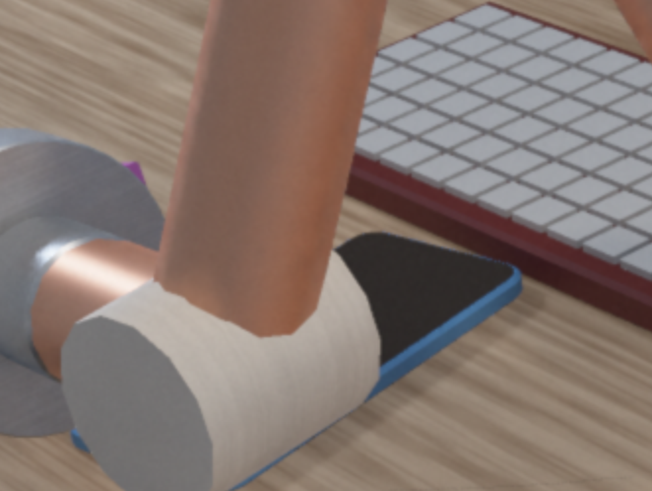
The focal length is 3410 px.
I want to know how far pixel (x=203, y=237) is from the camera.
The depth is 31.3 inches.

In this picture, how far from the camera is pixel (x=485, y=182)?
About 47.2 inches from the camera.

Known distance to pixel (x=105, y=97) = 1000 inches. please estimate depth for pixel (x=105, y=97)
Roughly 53.6 inches. The 1000 inches figure must have the wrong number or unit.

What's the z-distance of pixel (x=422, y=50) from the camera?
It's 51.7 inches away.

